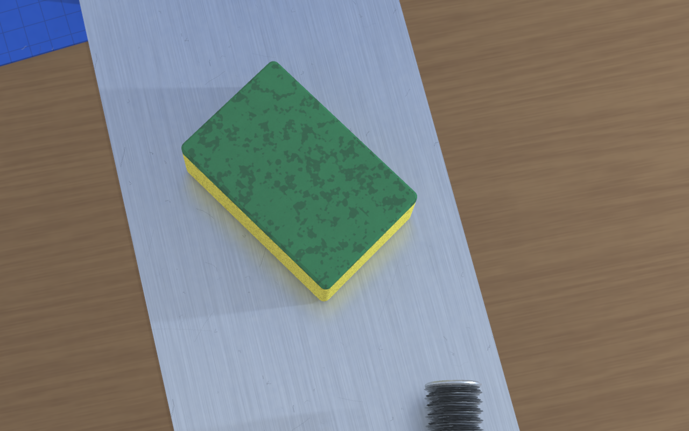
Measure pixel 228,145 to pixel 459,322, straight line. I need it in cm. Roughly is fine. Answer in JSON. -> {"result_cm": 14}
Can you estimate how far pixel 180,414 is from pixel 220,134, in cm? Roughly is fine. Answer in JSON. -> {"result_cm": 13}
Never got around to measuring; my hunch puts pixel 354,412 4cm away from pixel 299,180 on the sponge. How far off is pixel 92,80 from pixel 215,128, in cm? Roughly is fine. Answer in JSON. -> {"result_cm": 33}
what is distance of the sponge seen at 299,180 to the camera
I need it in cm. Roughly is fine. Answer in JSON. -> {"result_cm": 61}
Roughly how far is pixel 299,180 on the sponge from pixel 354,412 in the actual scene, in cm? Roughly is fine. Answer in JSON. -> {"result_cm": 11}
